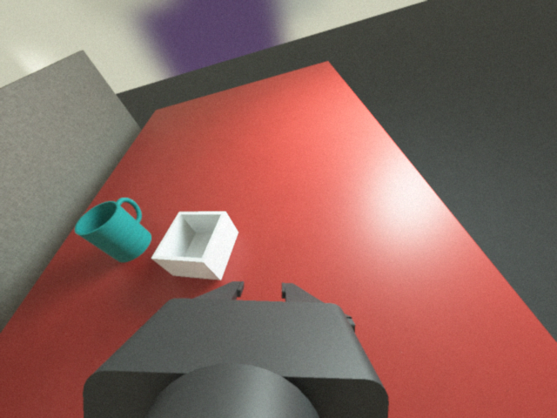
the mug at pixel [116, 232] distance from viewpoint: 40.1 centimeters.
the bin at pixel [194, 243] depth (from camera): 43.4 centimeters.
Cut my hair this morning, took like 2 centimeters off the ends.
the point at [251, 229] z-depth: 42.9 centimeters.
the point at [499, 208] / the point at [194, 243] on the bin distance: 129.5 centimeters.
